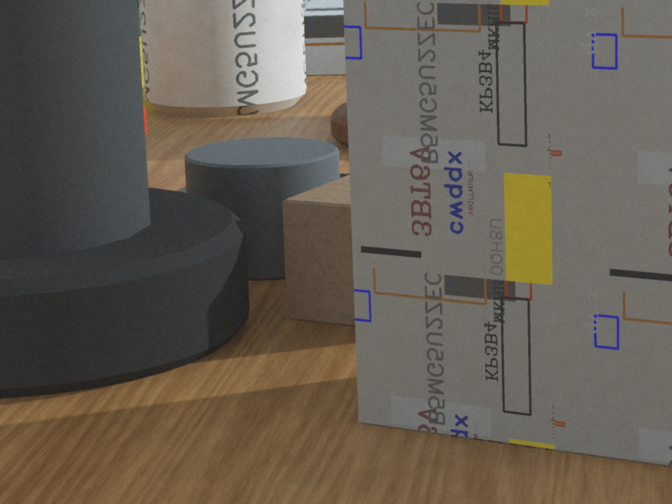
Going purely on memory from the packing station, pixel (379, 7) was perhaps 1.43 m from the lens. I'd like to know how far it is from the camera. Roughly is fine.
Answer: Approx. 0.51 m
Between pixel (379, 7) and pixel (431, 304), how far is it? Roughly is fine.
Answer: Approx. 0.08 m
